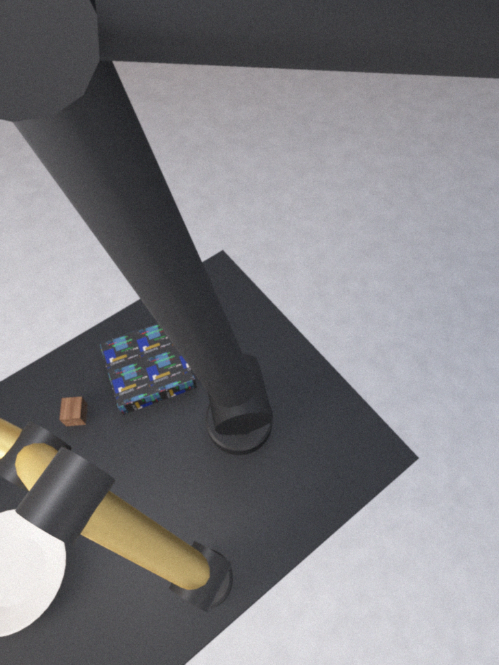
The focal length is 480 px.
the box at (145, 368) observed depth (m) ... 0.866
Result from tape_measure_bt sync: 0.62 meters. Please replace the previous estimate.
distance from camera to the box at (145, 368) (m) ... 0.62
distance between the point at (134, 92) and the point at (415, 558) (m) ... 1.867
